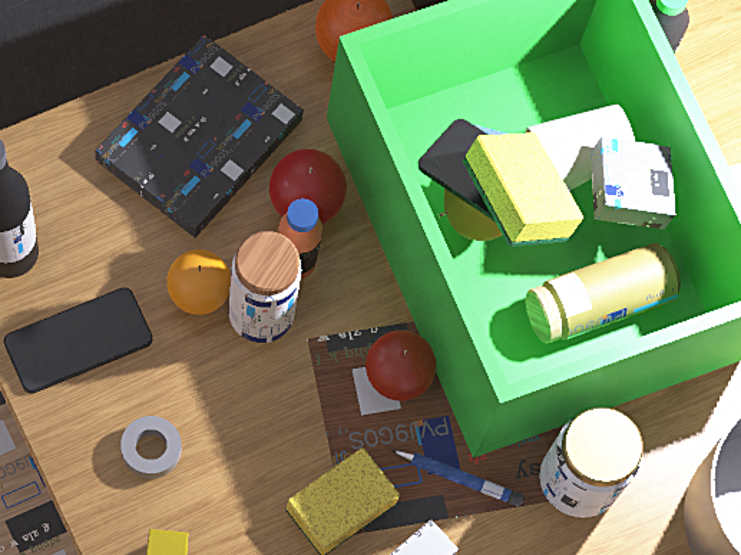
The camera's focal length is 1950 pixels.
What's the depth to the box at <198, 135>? Roughly 2.02 metres from the viewpoint.
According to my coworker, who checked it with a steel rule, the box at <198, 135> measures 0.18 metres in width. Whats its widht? I'll go with the given 0.18 metres.
